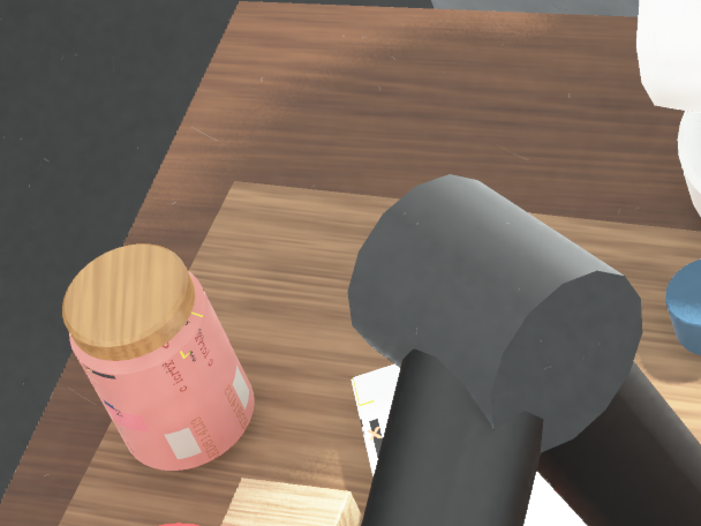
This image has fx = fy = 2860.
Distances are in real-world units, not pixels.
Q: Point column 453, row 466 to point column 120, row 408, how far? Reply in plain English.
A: Straight-line distance, point column 453, row 466 to point column 120, row 408: 52.8 cm.
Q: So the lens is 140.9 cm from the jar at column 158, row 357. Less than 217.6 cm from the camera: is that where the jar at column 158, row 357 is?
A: Yep.
